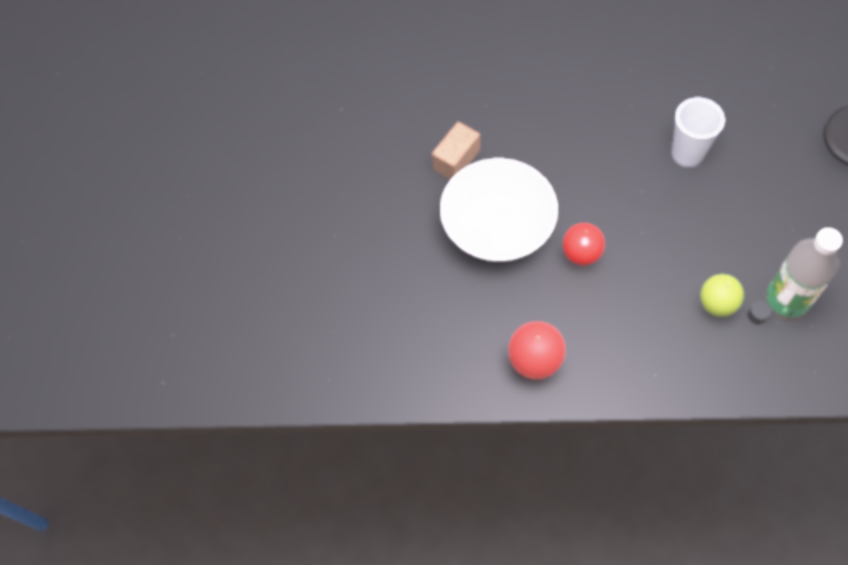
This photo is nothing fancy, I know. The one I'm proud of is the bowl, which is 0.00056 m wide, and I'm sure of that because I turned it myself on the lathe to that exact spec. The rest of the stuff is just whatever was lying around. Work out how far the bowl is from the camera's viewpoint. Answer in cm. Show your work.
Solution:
0.00056 m can't be right, so I'll go by the picture.
Physical size ≈ 16.8 cm
Edge pixels: (442, 210), (556, 210)
Size in pixels = 556 − 442 = 114 px
Focal length ≈ 910 px
Distance from the camera = focal length × physical size / size in pixels = 910 × 16.8 / 114 = 134.1 cm
